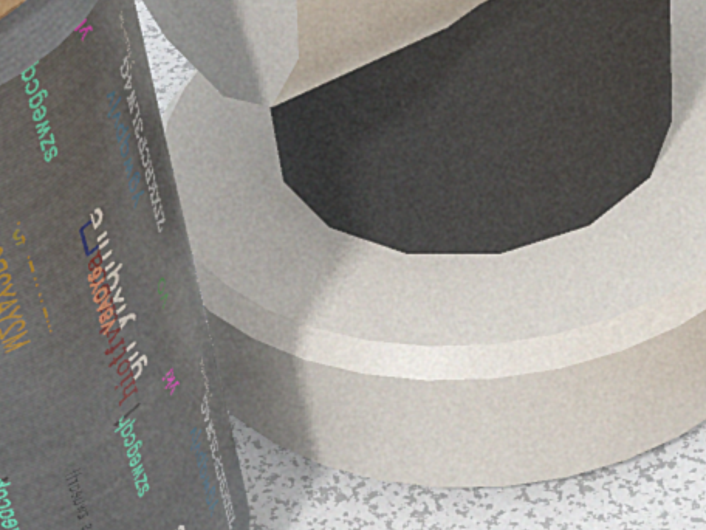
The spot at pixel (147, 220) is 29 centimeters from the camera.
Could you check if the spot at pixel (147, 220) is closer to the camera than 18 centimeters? no
